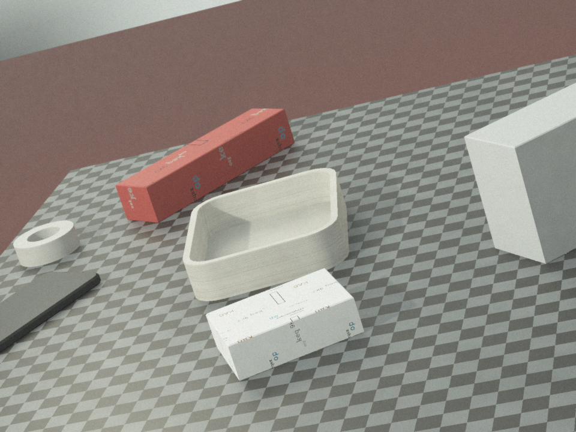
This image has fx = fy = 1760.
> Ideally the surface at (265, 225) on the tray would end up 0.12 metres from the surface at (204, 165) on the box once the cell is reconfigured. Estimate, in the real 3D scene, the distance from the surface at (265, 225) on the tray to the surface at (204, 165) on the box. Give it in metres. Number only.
0.16
